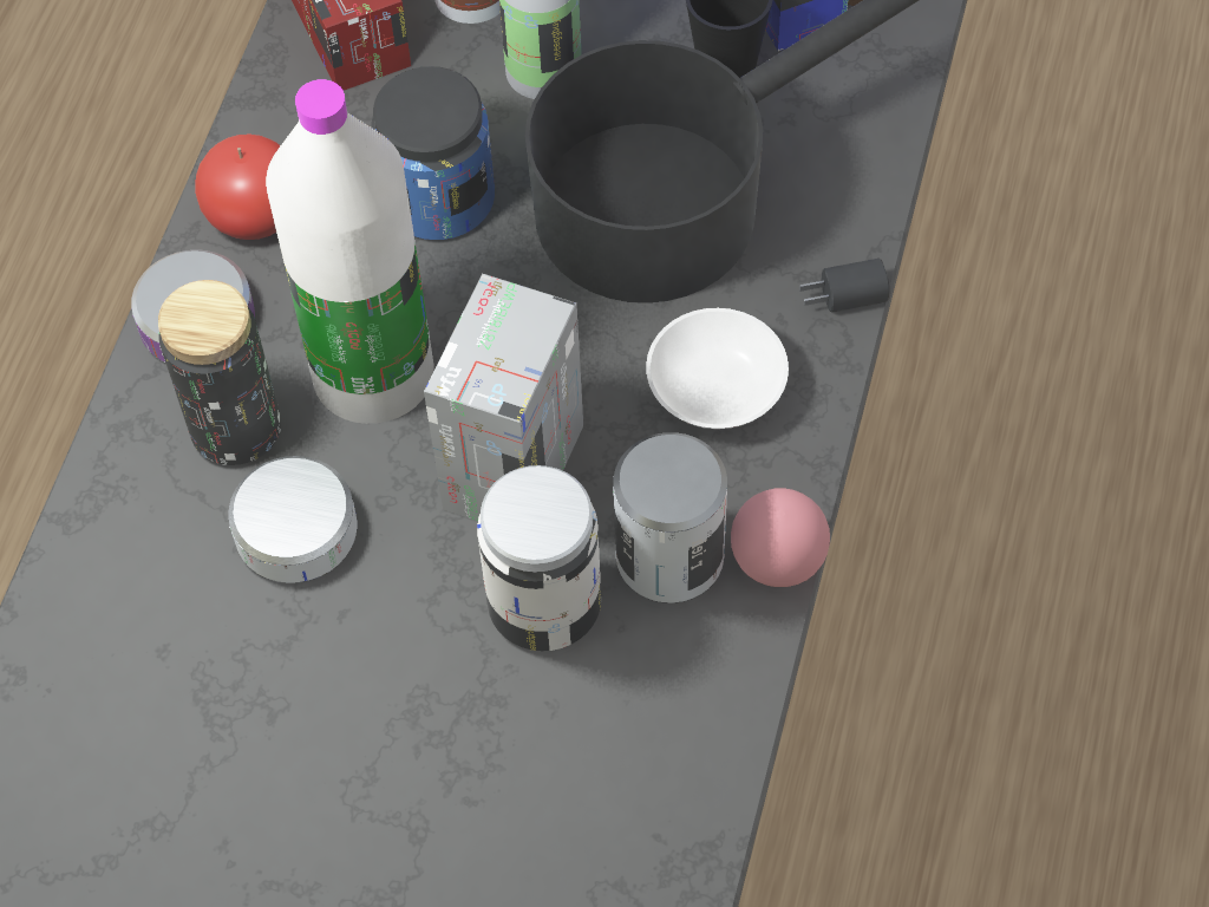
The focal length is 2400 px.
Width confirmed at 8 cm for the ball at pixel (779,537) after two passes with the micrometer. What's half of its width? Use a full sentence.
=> That comes to 4 cm.
